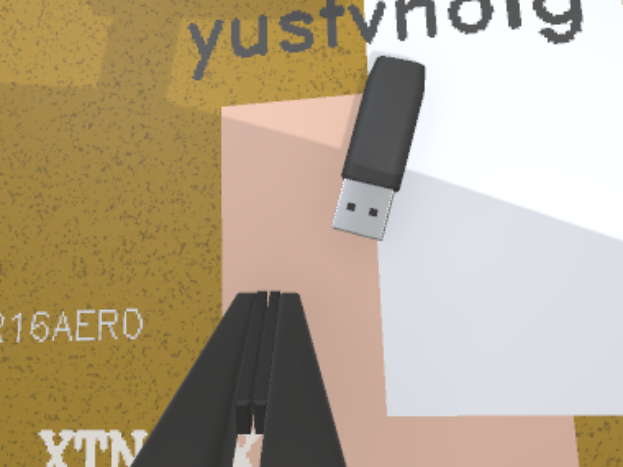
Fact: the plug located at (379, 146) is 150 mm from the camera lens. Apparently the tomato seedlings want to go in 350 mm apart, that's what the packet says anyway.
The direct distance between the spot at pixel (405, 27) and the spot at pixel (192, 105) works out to 74 mm.
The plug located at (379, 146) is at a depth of 150 mm.
